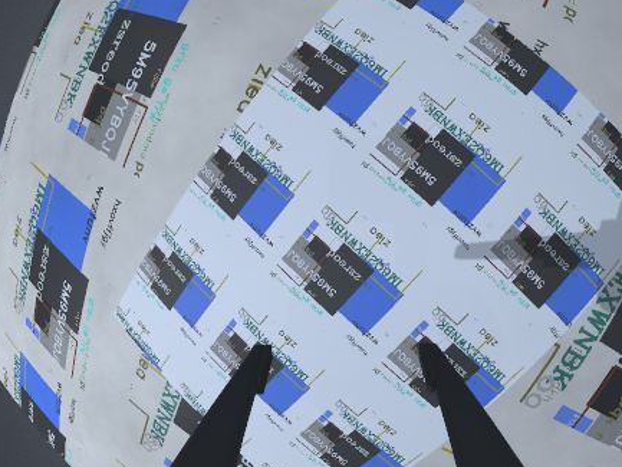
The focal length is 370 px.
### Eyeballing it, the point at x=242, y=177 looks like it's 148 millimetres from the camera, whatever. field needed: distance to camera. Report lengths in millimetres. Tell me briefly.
Approximately 205 mm.

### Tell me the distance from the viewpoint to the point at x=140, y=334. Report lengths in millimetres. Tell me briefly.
237 mm or so.

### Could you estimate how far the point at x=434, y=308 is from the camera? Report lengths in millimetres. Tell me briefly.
Estimated at 177 mm.

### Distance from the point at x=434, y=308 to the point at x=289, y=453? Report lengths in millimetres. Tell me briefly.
roughly 130 mm

